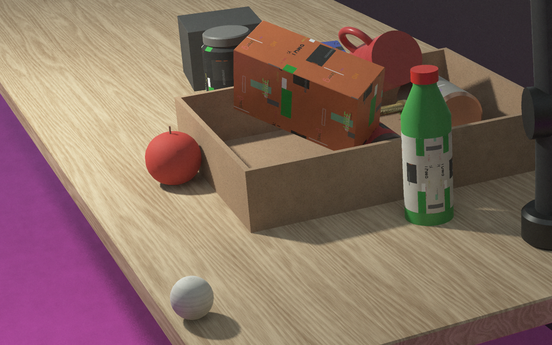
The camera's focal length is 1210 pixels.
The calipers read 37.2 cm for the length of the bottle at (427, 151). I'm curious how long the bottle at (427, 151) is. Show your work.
Actual size ≈ 37.2 cm (as stated)
So the length is 37.2 cm.
